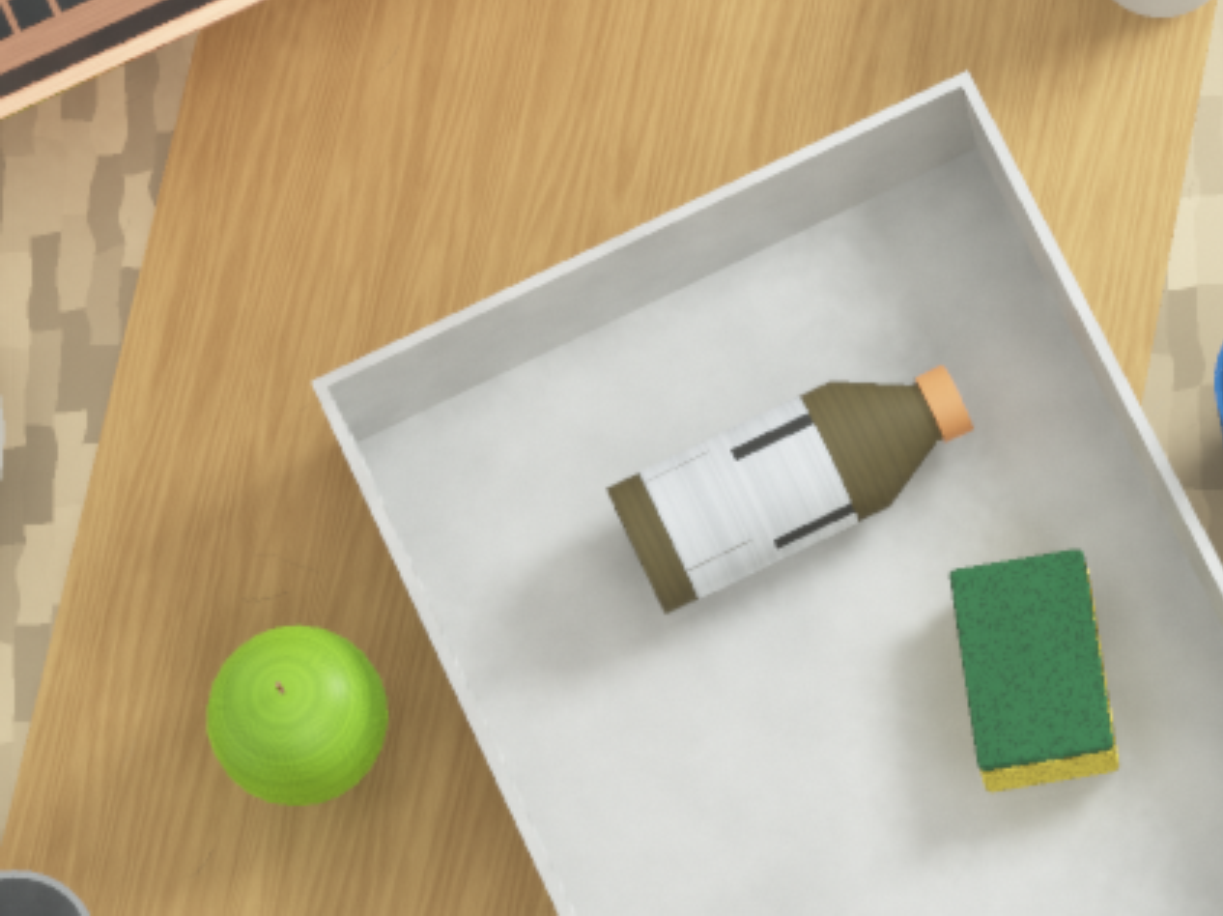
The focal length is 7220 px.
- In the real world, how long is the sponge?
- 0.09m
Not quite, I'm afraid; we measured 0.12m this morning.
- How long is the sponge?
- 0.12m
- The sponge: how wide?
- 0.07m
